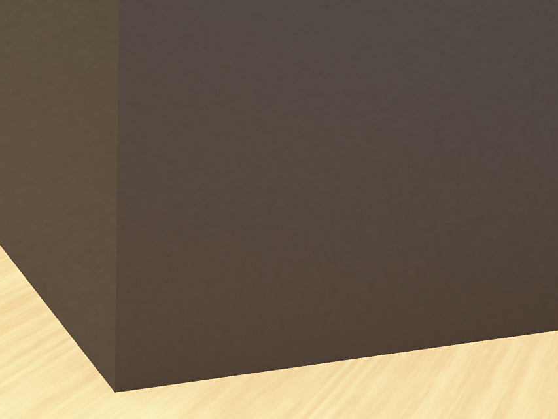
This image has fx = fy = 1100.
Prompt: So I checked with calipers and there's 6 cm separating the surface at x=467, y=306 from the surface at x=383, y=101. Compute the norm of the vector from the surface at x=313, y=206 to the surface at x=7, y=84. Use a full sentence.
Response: The Euclidean distance from the surface at x=313, y=206 to the surface at x=7, y=84 measures 11.6 cm.

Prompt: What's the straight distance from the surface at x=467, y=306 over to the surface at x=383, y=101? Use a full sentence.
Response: The straight-line distance between the surface at x=467, y=306 and the surface at x=383, y=101 is 6 cm.

